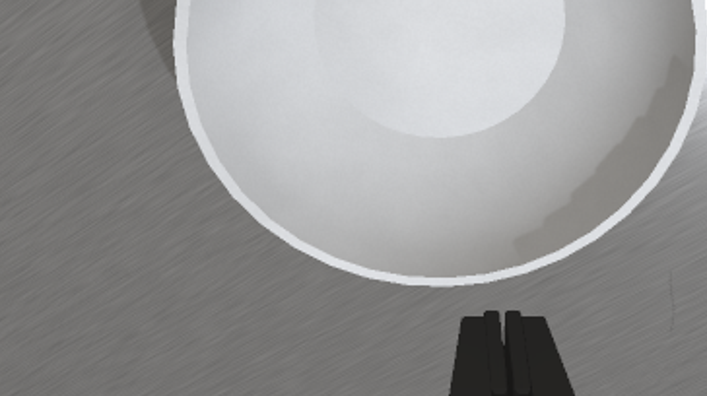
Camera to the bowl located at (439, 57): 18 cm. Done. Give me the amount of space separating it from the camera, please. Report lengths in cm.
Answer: The answer is 18 cm.
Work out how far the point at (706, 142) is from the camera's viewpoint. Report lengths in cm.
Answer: The camera is 19 cm from the point at (706, 142).
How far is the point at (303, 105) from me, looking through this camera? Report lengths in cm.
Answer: Depth: 18.3 cm.
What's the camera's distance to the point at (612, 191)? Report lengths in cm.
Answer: 17.2 cm from the camera.
